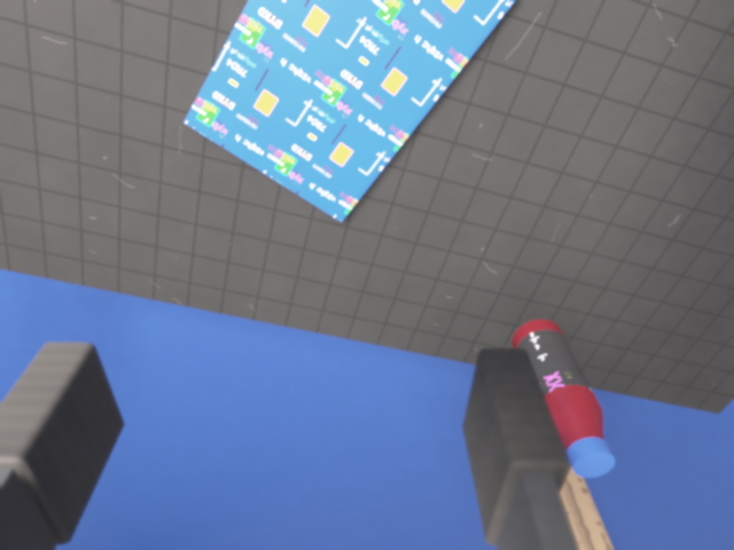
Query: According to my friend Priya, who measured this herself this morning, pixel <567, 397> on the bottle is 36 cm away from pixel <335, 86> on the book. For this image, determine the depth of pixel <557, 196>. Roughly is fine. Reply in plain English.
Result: It's 50 cm away.
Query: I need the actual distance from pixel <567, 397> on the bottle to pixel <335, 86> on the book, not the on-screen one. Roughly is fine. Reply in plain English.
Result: It's 36 cm.
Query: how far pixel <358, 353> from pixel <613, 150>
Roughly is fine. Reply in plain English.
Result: It comes to 129 cm.
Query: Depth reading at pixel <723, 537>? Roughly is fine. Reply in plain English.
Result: Depth: 234 cm.
